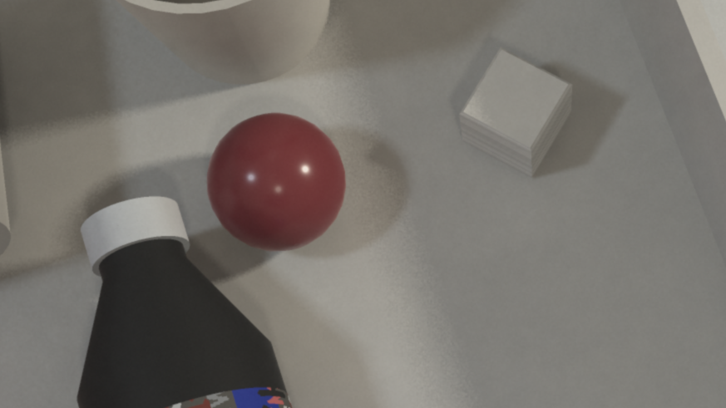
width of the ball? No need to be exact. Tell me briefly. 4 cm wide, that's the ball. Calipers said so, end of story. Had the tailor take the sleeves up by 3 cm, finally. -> 4 cm
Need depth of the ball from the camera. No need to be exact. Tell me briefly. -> 46 cm from the camera.
